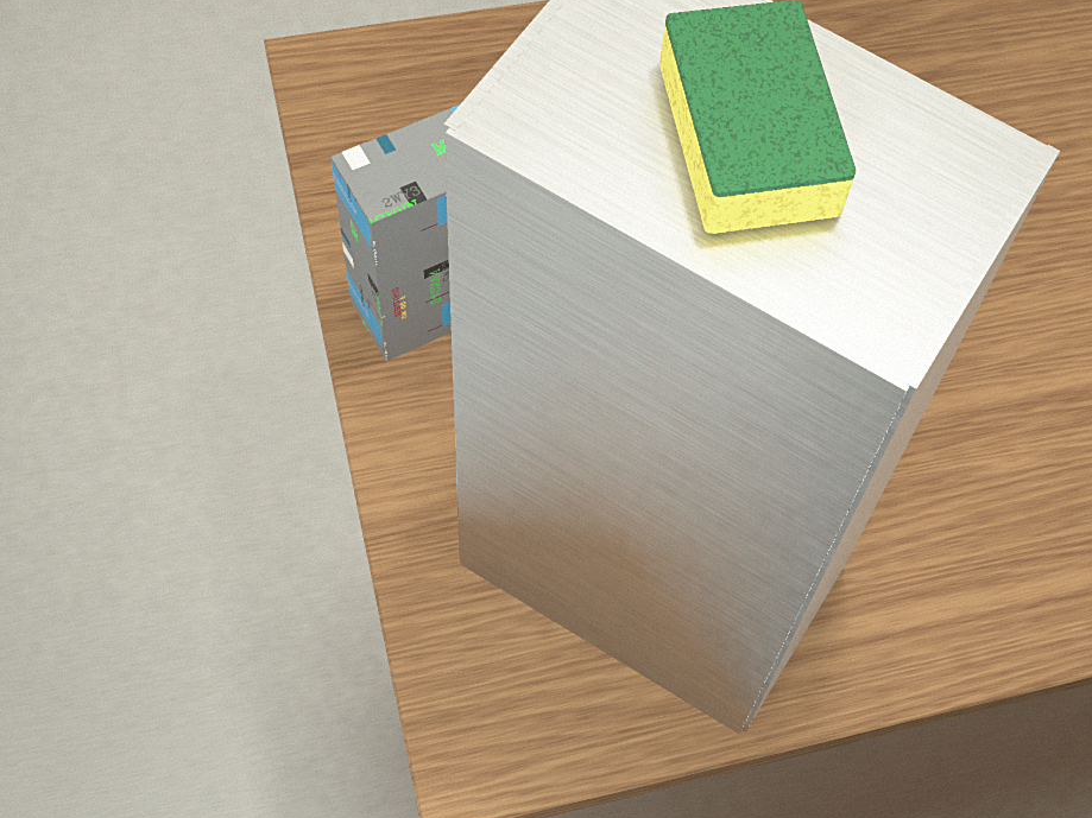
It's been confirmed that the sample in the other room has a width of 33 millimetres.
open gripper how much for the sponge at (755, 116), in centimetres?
7.6cm

